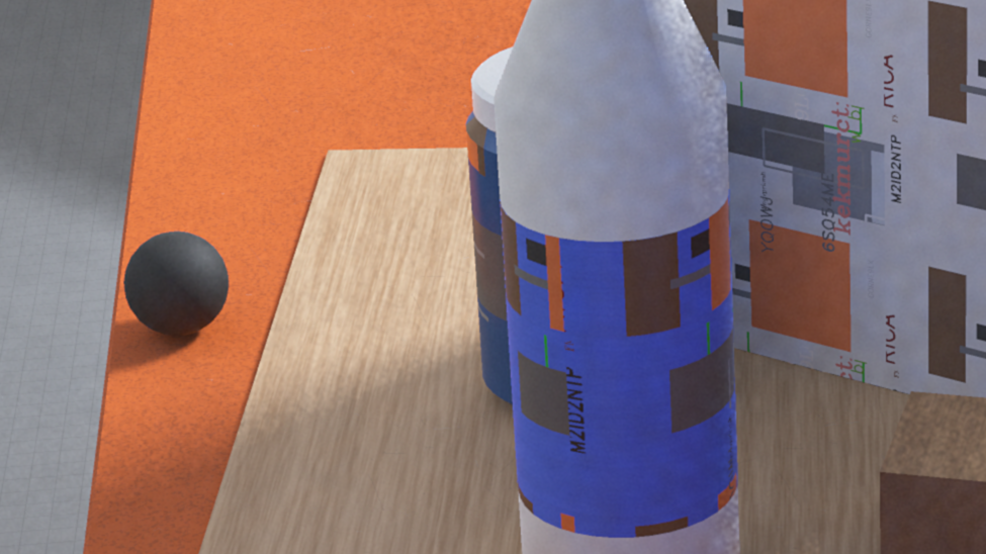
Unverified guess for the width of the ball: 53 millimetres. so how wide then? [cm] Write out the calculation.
Distance ≈ 133.6 cm
Endpoints: (123, 283), (229, 283)
Apparent size = 229 - 123 = 106 px
Focal length ≈ 3290 px
Real size = distance × apparent size / focal length = 133.6 × 106 / 3290 = 4.3 cm
